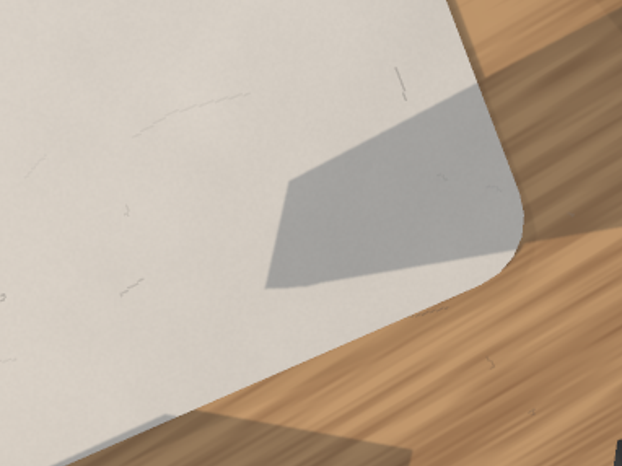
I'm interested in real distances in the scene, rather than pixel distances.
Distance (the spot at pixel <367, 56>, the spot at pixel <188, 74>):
32 millimeters
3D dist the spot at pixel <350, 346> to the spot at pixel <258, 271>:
23 millimeters
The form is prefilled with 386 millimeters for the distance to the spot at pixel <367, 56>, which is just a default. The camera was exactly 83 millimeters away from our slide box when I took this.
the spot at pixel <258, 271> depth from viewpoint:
182 millimeters
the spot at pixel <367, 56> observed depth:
179 millimeters
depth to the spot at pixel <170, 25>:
174 millimeters
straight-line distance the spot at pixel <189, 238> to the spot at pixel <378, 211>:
35 millimeters
